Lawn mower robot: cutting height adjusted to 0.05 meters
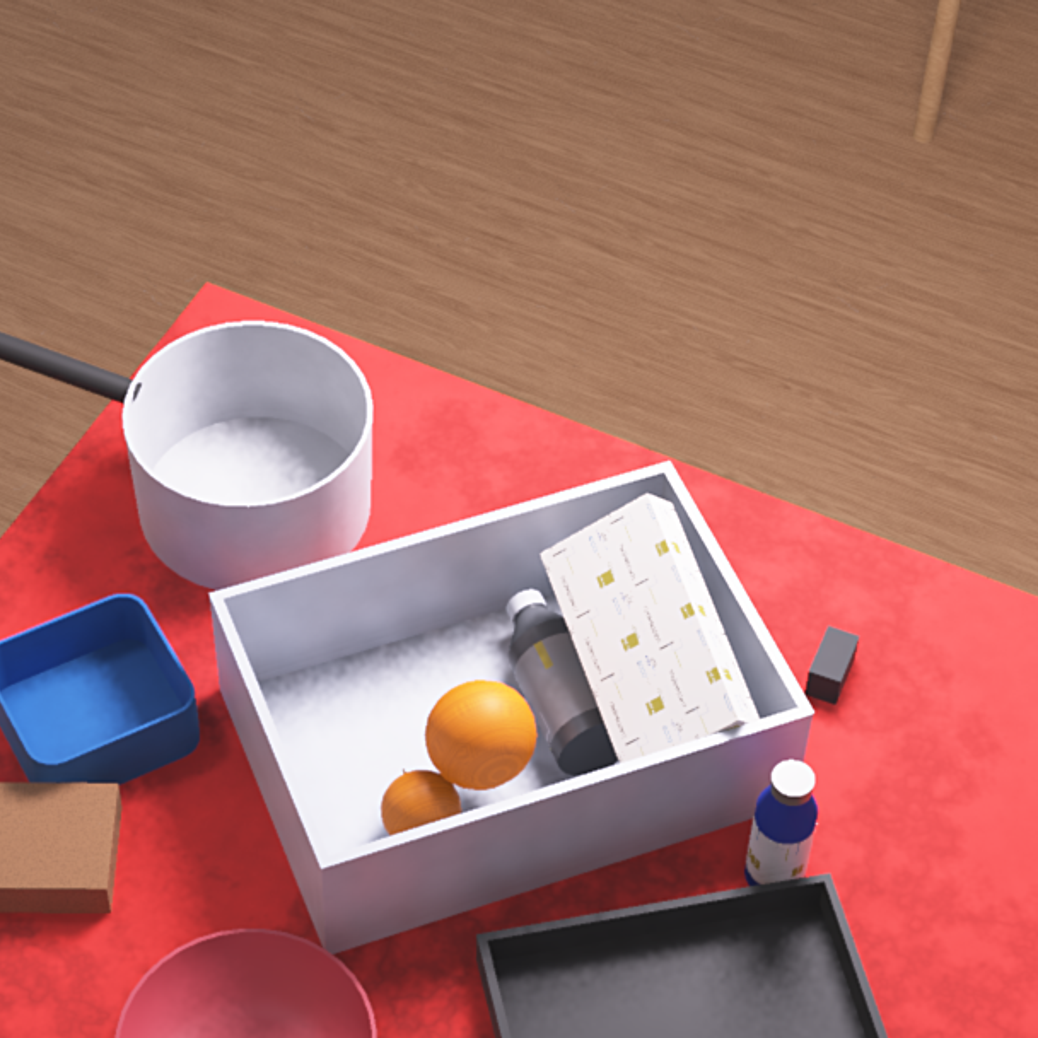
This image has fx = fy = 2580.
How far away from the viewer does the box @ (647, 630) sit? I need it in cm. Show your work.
Physical size ~ 18.5 cm
Edge pixels: (600, 520), (690, 742)
Size in pixels = sqrt((690 - 600)**2 + (742 - 520)**2) = 240 px
Depth = focal length * physical size / size in pixels = 2580 * 18.5 / 240 = 198.9 cm
